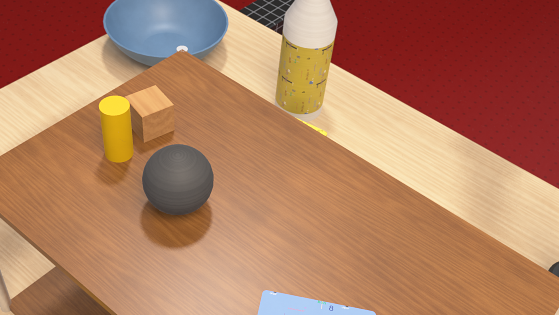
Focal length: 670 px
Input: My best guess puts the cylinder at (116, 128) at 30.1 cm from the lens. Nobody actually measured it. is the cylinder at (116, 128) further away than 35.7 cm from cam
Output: yep
